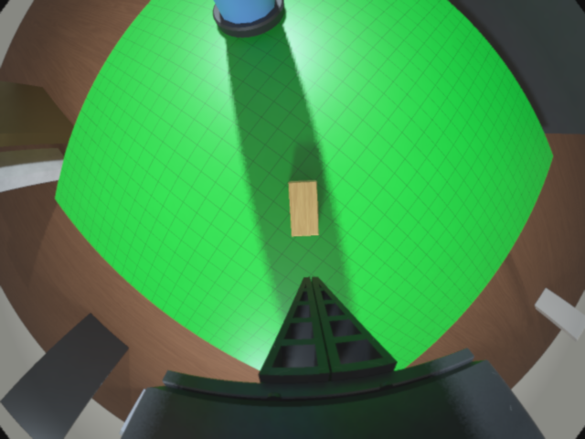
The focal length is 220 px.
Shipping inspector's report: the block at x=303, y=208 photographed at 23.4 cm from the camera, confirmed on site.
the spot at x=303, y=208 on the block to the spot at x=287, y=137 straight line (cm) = 8
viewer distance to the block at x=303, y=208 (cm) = 23.4
